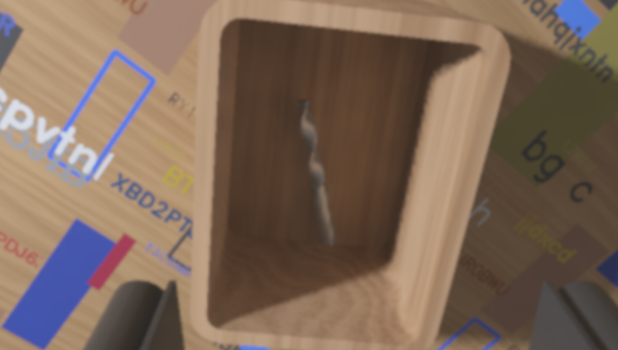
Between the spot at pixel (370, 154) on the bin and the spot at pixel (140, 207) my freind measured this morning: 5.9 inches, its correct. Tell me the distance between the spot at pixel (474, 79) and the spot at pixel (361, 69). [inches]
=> 3.8 inches
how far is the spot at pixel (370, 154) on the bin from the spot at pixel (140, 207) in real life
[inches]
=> 5.9 inches
